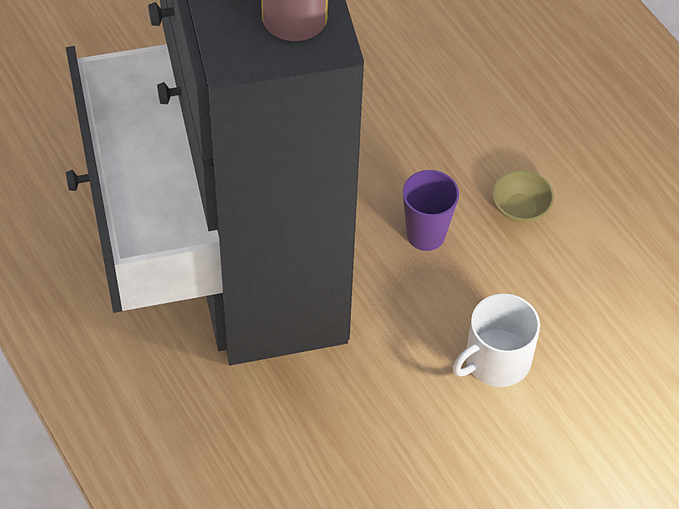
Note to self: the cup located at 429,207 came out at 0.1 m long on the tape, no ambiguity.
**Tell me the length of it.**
It's 0.1 m long.

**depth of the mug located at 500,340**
2 m from the camera.

